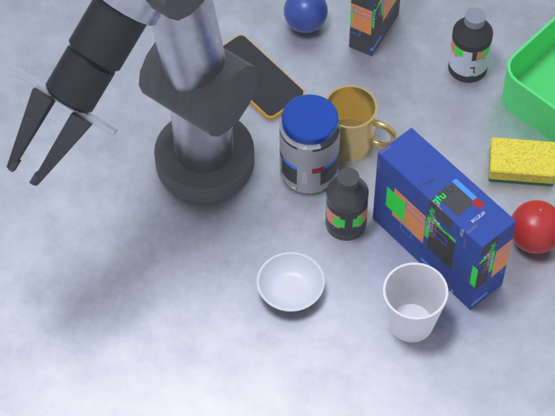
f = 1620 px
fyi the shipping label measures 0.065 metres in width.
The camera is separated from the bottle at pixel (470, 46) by 2.34 metres.
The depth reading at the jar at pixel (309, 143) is 2.2 metres.
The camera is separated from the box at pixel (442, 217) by 2.11 metres.
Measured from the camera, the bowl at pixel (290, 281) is 2.23 metres away.
